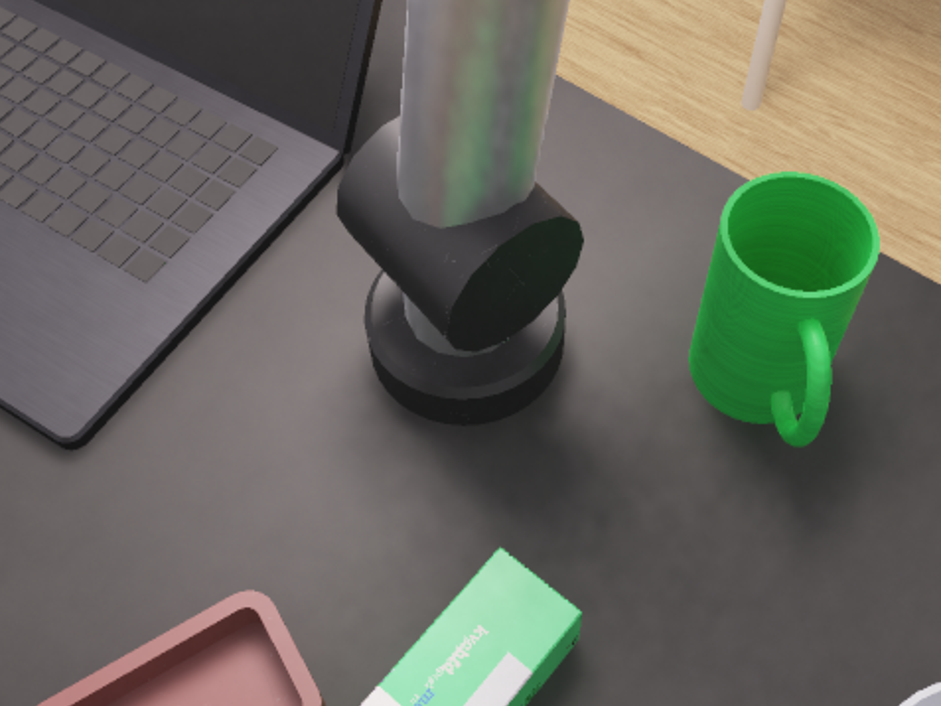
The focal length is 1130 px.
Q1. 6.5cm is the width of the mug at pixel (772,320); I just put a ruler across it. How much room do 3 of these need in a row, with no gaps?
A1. 19.5cm.

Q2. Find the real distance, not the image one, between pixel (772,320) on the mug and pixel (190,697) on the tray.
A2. 30cm.

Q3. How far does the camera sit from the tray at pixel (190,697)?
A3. 48.9cm.

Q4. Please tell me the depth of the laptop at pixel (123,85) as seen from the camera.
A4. 68cm.

